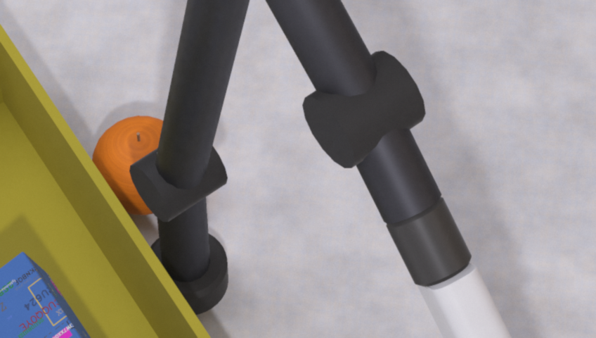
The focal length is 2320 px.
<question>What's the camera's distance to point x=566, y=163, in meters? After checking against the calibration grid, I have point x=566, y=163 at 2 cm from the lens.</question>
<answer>I think there's been a mix-up: it looks like 2m, not 2 cm.</answer>
